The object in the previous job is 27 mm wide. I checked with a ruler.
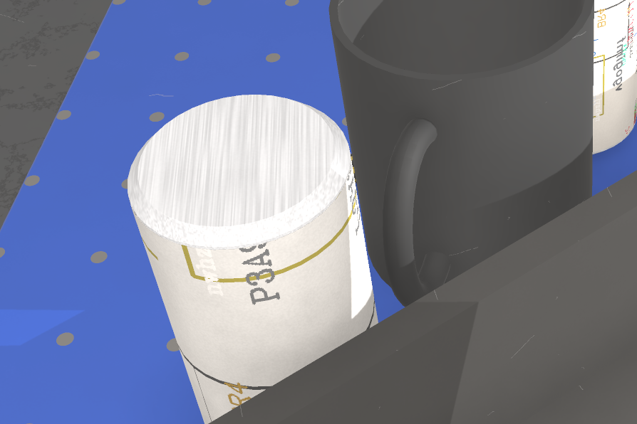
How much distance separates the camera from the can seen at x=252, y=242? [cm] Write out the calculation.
True span ≈ 6.4 cm
Edge pixels: (156, 280), (359, 212)
Span in pixels = √((359 − 156)² + (280 − 212)²) = 214 px
Focal length ≈ 1340 px
Distance from the camera = focal length × true span / span in pixels = 1340 × 6.4 / 214 = 40.1 cm
